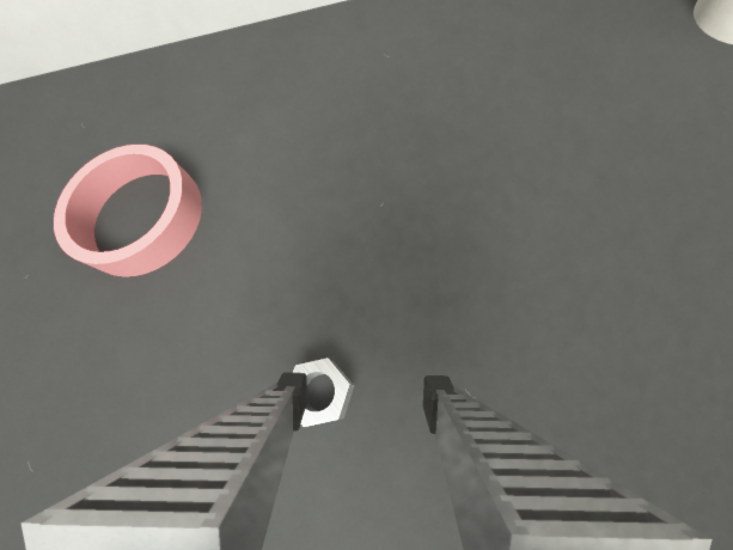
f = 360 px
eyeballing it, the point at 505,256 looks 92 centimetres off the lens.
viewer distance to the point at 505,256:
22 centimetres
